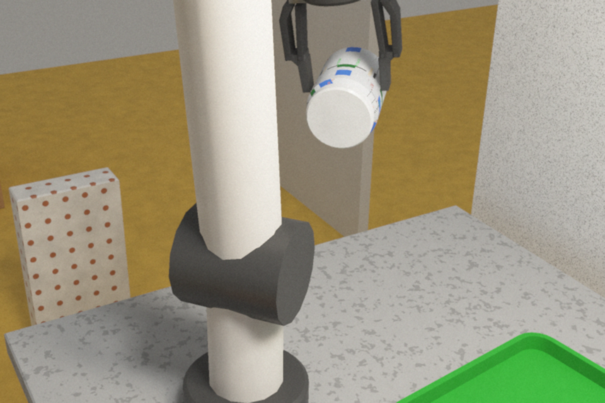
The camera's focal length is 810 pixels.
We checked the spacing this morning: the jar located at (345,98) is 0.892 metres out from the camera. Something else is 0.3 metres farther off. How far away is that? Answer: 1.192 metres
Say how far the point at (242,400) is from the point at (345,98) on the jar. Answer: 0.344 metres
